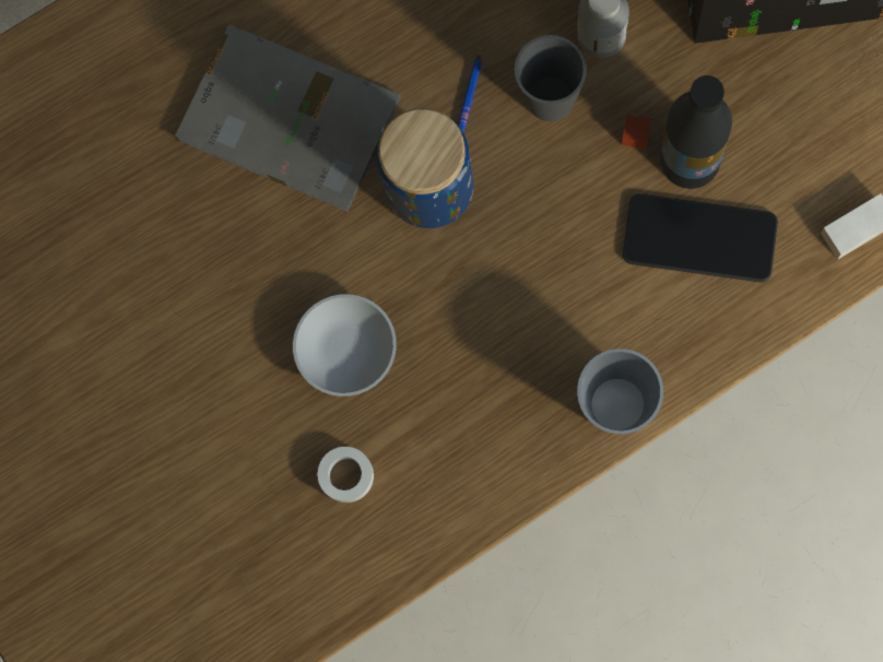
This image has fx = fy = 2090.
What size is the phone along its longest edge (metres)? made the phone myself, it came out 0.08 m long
0.08 m.

